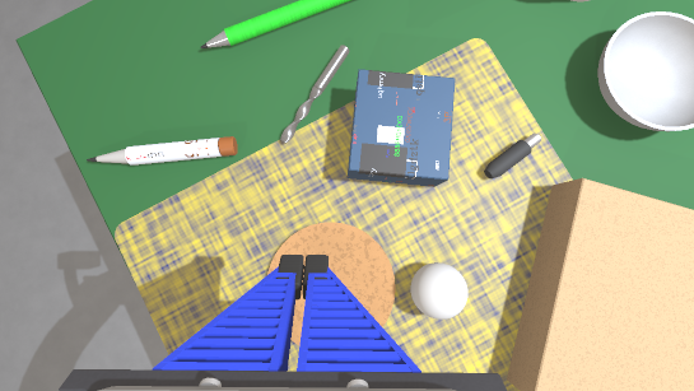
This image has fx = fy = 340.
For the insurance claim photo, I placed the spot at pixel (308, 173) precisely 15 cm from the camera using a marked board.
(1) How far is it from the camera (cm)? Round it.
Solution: 15
